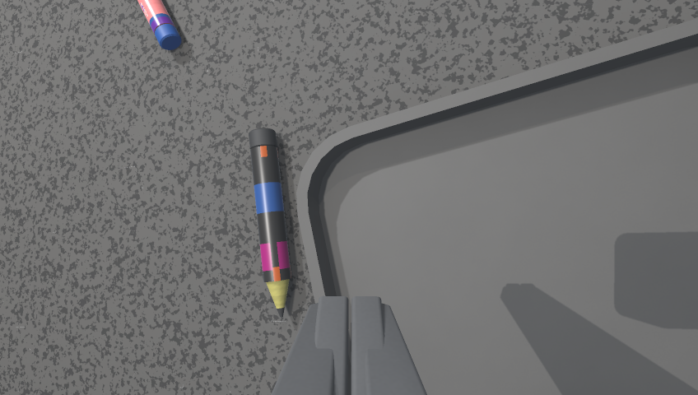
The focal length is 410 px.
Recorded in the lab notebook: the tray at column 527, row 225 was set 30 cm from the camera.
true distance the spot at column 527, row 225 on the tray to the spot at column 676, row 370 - 12.9 cm
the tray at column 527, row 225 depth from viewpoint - 30 cm
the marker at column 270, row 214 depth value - 34.4 cm
